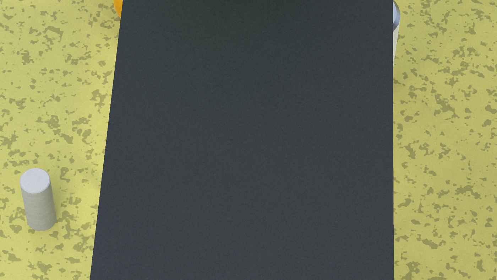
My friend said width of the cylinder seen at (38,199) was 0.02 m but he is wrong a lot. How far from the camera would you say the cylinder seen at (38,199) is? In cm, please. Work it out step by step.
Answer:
Actual span ≈ 2.8 cm
Endpoints: (23, 201), (53, 197)
Span in the image = √((53 - 23)² + (201 - 197)²) = 30 px
Focal length ≈ 1610 px
Distance from the camera = focal length · actual span / span in the image = 1610 · 2.8 / 30 = 150.3 cm
